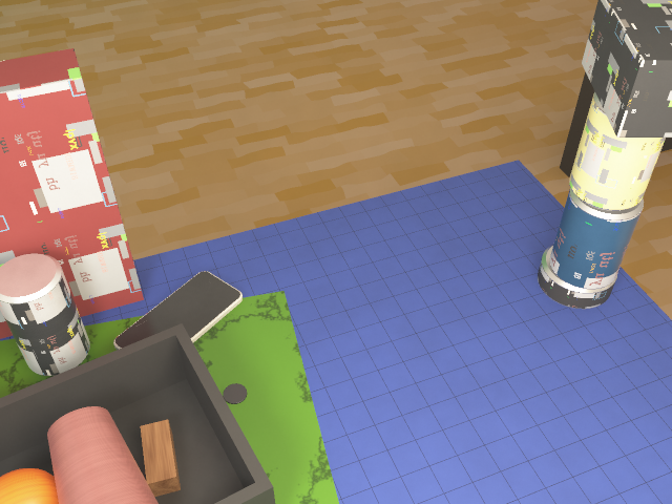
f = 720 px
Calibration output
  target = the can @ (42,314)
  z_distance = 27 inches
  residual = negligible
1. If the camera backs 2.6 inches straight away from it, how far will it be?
29.6 inches
